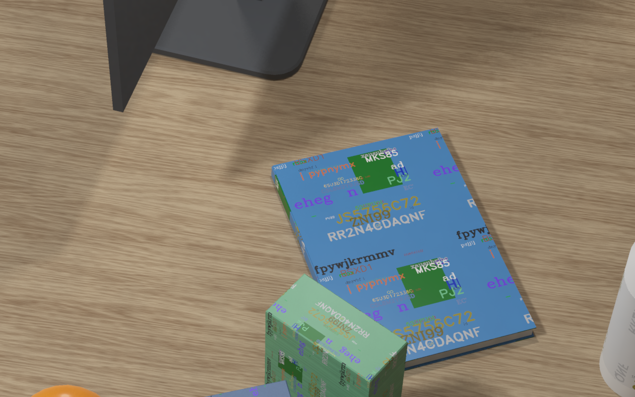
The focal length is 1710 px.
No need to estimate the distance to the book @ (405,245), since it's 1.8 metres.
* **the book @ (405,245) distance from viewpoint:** 1.8 metres
